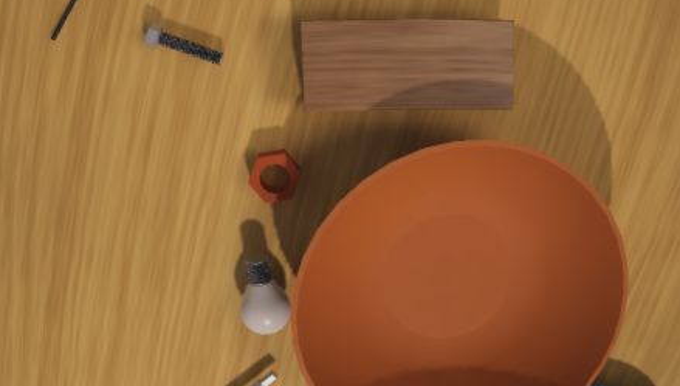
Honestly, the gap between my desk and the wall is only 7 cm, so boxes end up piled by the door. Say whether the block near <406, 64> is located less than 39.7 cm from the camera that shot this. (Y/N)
Y

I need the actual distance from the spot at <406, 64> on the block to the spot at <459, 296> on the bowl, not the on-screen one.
~14.8 cm

